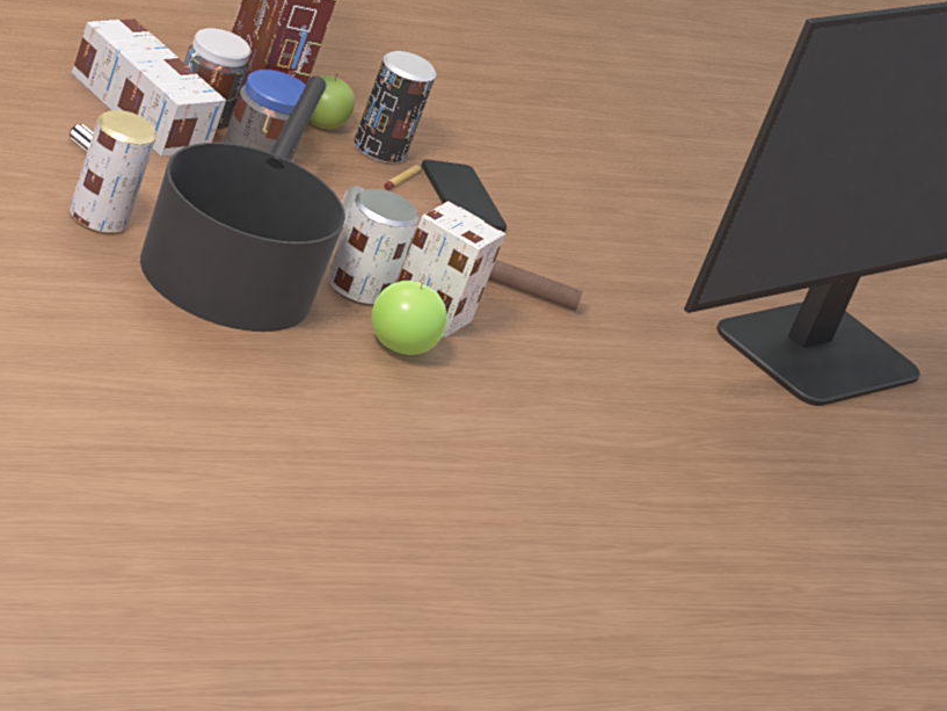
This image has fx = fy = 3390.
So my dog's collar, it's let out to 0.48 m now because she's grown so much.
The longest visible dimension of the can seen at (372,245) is 0.13 m.
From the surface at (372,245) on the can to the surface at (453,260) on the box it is 0.09 m.
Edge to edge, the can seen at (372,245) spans 0.07 m.
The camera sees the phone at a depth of 4.03 m.
